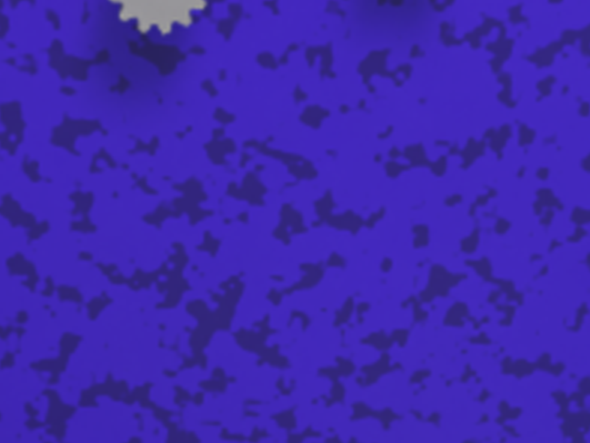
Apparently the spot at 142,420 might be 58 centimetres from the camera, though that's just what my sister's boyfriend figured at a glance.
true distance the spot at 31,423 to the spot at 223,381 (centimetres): 6
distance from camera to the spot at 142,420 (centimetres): 44.9
